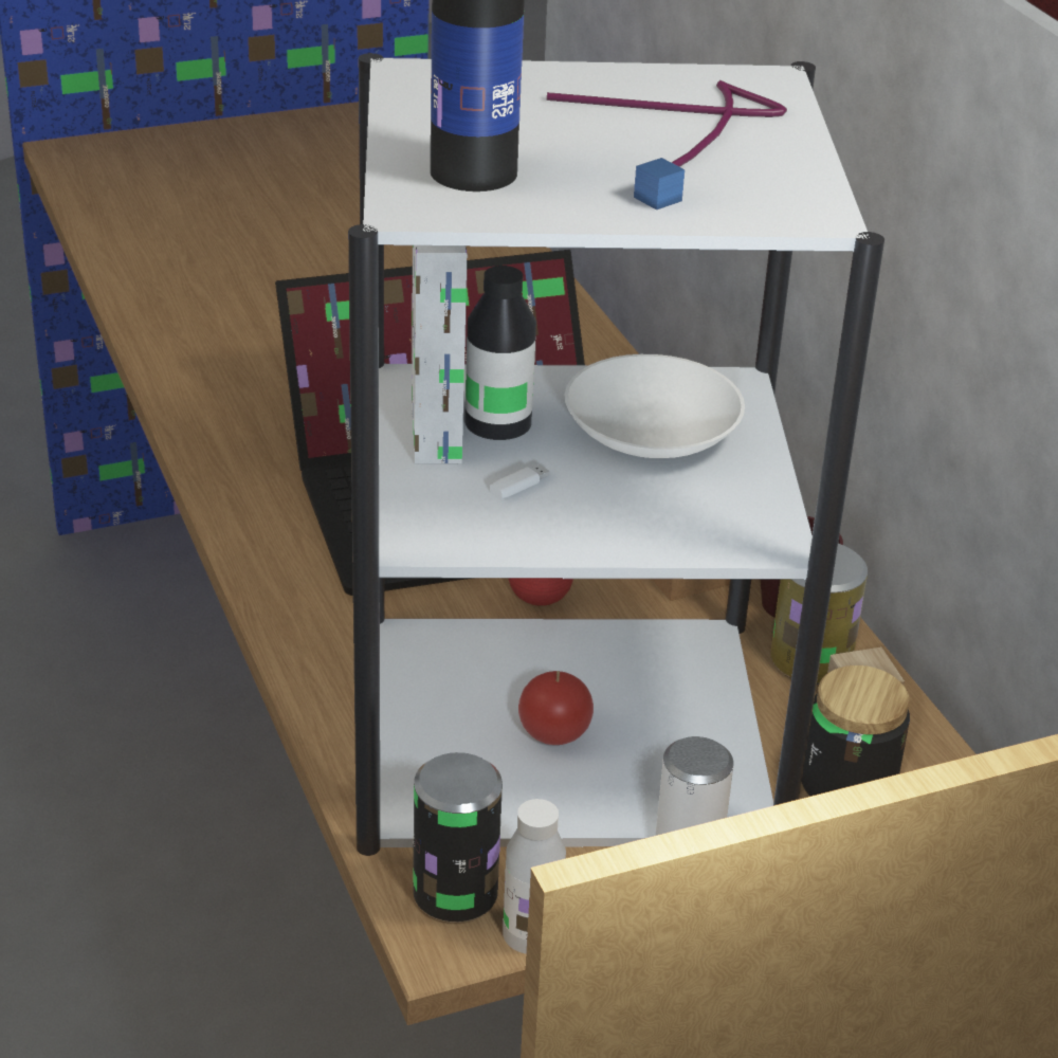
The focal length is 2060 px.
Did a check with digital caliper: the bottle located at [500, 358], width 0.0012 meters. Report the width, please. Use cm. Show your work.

0.0012 meters can't be right, so I'll go by the picture.
Distance ≈ 159.7 cm
Opposite edges: (467, 351), (535, 353)
Apparent size = √((535 − 467)² + (353 − 351)²) = 68 px
Real size = distance × apparent size / focal length = 159.7 × 68 / 2060 = 5.3 cm
